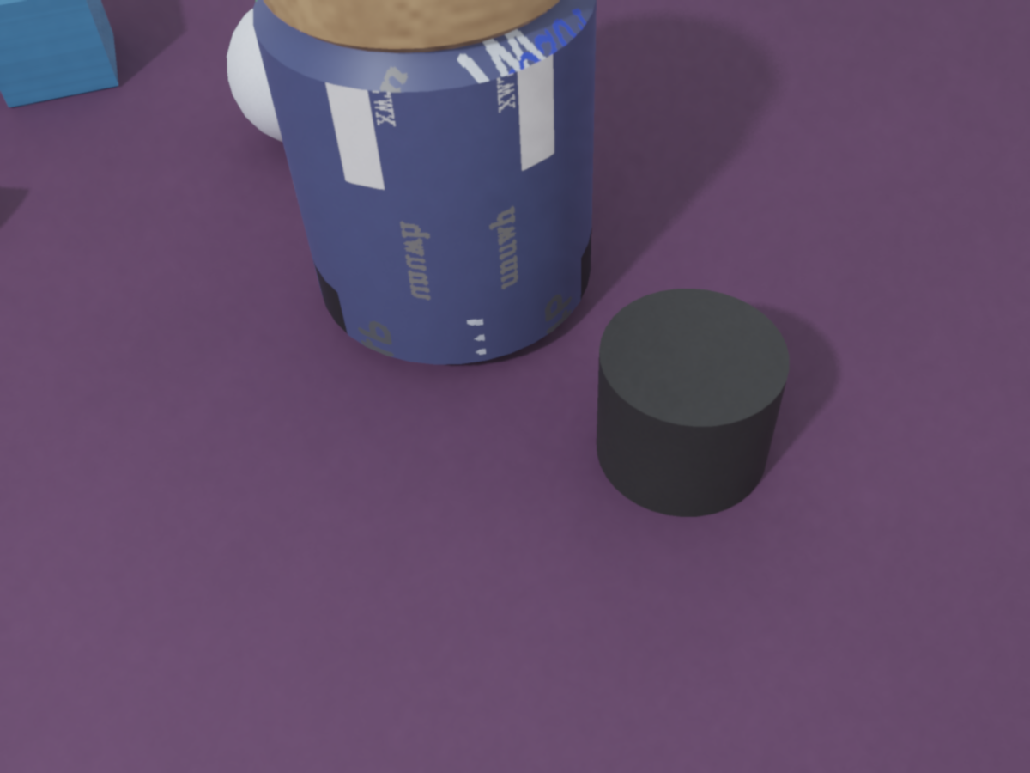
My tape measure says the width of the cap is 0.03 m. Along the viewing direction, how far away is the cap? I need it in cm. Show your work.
True size = 3.0 cm (from the question)
Edges: (598, 380), (775, 423)
Size in pixels = √((775 − 598)² + (423 − 380)²) = 182 px
Focal length ≈ 1010 px
Distance from the camera = focal length × true size ÷ size in pixels = 1010 × 3.0 ÷ 182 = 16.6 cm
